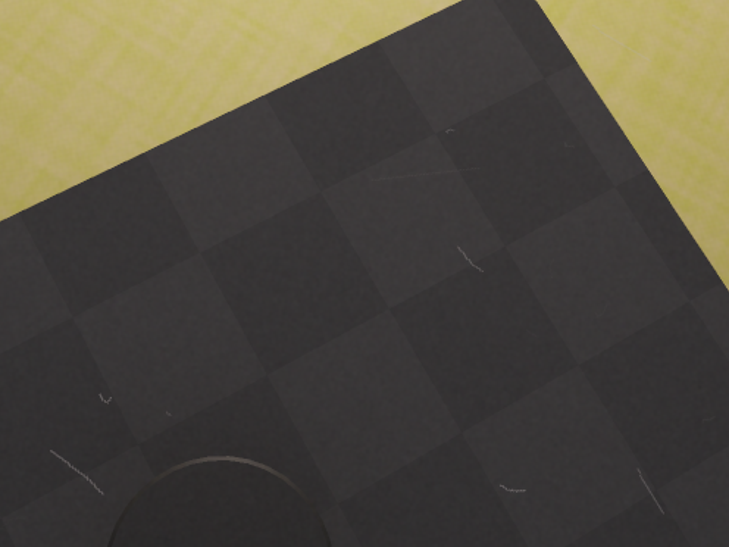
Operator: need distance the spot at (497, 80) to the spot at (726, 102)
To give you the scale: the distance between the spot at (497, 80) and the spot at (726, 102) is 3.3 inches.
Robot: 3.3 inches
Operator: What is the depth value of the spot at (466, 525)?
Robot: Roughly 12.8 inches
